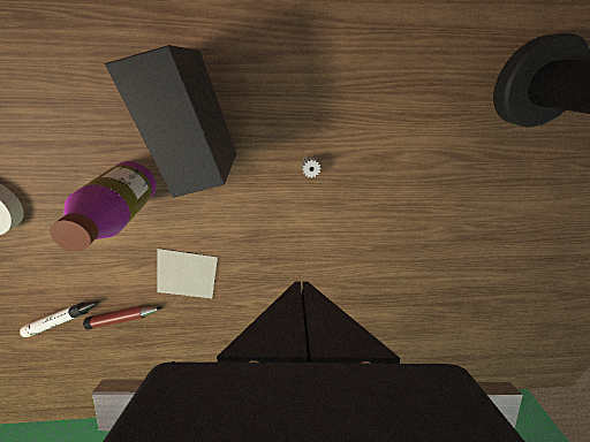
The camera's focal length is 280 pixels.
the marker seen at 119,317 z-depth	418 millimeters
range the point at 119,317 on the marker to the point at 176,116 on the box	350 millimeters
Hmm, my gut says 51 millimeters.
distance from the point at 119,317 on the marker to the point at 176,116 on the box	350 millimeters
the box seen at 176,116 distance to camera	214 millimeters
